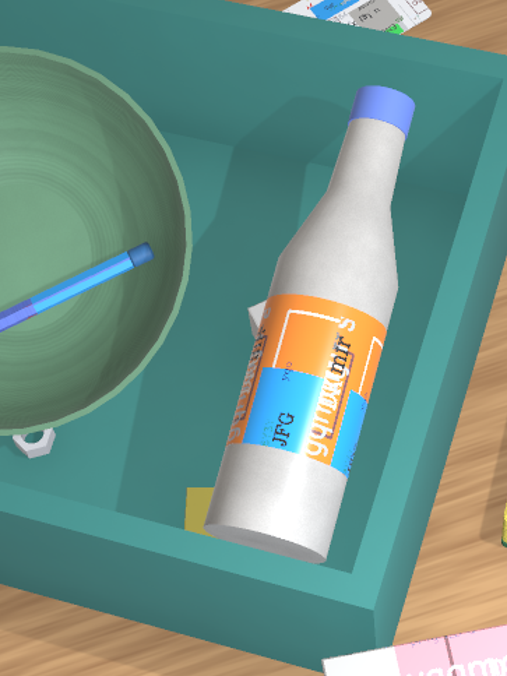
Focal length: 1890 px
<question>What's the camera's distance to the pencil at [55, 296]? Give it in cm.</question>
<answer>About 96.4 centimeters.</answer>
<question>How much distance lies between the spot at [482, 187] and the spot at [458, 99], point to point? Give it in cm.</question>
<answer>About 7.4 centimeters.</answer>
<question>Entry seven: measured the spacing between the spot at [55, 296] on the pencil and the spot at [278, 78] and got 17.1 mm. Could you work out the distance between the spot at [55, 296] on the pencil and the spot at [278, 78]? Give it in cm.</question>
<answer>Roughly 17.1 centimeters. The 17.1 mm figure must have the wrong number or unit.</answer>
